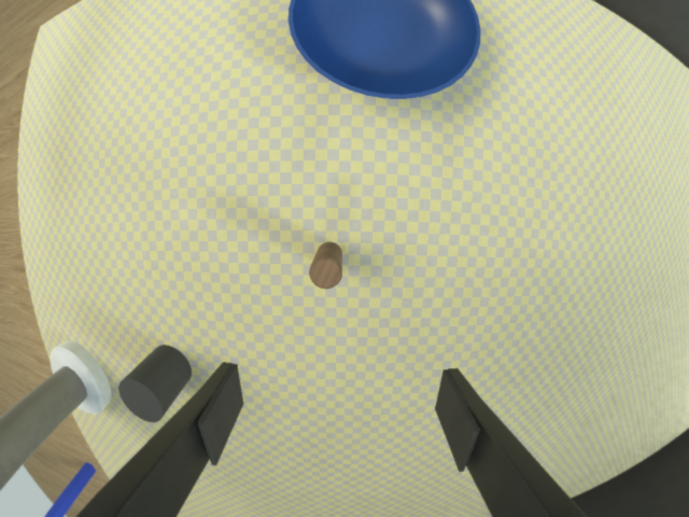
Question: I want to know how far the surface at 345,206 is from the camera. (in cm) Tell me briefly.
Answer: 20.6 cm.

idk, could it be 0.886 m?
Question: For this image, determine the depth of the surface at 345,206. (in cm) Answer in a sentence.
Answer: The surface at 345,206 sits about 20.6 cm away.

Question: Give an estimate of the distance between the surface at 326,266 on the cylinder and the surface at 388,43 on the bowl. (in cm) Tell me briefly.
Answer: Straight line: 16.1 cm.

